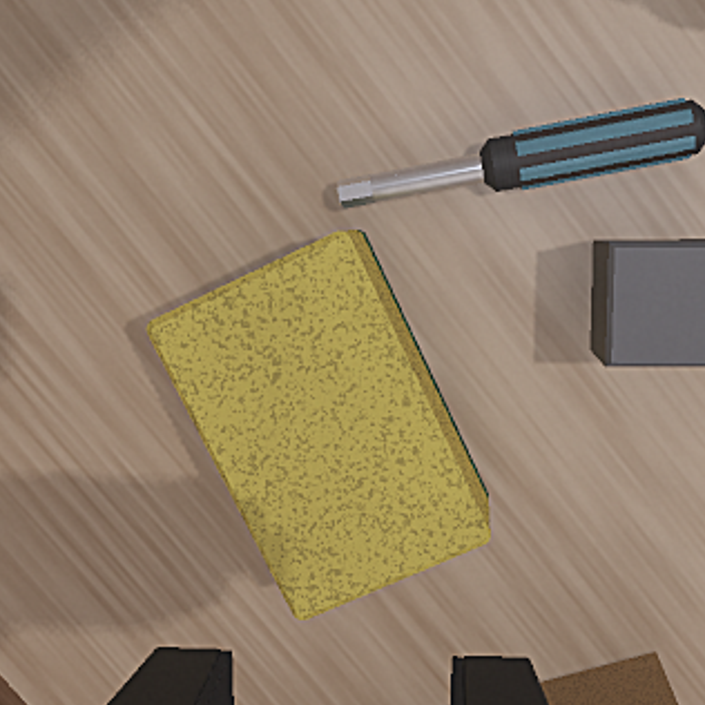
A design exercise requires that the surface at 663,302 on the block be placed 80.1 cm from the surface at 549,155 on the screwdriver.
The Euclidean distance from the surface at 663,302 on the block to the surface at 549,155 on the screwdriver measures 5.1 cm.
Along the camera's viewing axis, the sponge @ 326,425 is 22.7 cm out.
